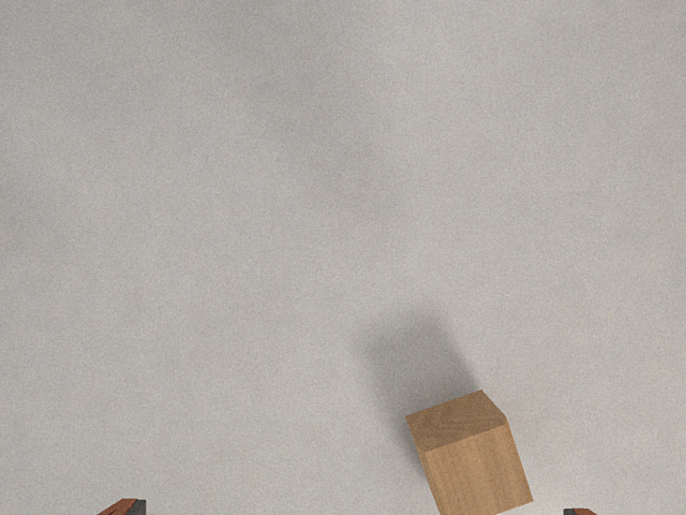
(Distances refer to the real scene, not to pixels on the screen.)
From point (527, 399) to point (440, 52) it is 115 mm.
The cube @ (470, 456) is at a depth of 149 mm.
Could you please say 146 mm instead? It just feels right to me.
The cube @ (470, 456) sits 149 mm from the camera.
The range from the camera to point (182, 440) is 172 mm.
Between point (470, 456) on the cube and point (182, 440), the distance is 90 mm.
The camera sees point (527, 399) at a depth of 175 mm.
